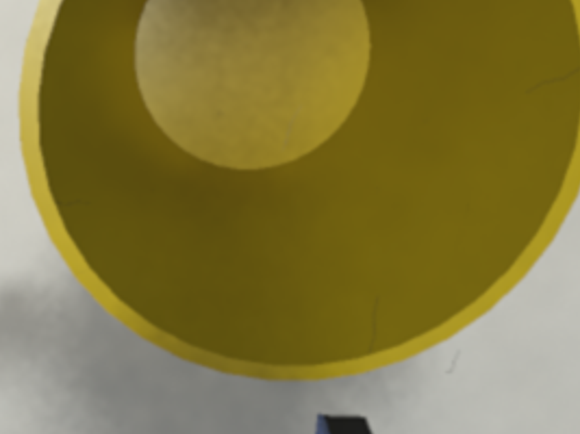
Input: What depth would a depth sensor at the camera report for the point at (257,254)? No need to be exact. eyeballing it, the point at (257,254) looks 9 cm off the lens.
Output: 18 cm
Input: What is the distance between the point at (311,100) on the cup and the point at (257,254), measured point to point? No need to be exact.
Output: 5 cm
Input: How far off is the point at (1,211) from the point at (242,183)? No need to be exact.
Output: 6 cm
